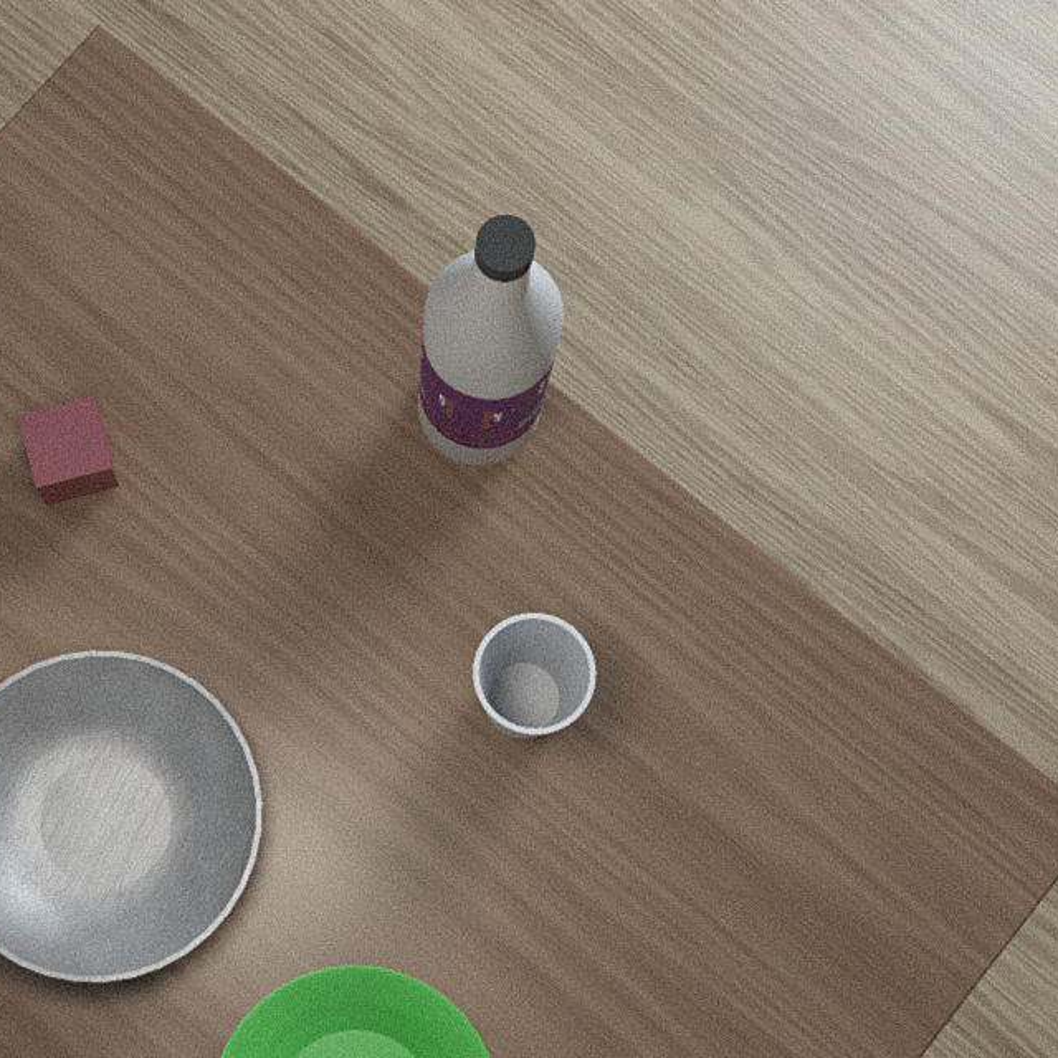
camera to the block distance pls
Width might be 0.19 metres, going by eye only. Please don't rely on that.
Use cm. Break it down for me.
True size ≈ 4.8 cm
Edges: (31, 460), (108, 441)
Size in pixels = √((108 − 31)² + (460 − 441)²) = 79 px
Focal length ≈ 2330 px
Distance = focal length × true size ÷ size in pixels = 2330 × 4.8 ÷ 79 = 141.6 cm
